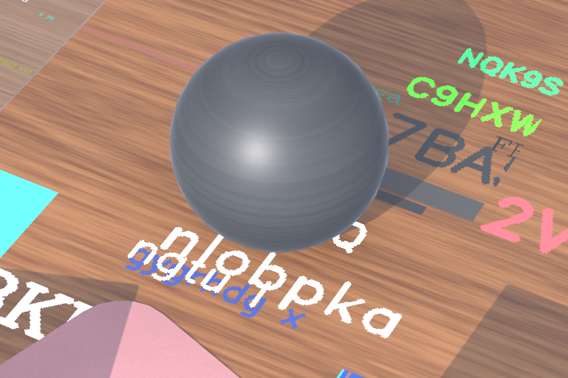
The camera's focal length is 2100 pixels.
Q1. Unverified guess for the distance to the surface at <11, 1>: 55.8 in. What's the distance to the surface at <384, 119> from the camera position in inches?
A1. roughly 21.1 in

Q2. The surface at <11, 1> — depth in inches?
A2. roughly 78 in

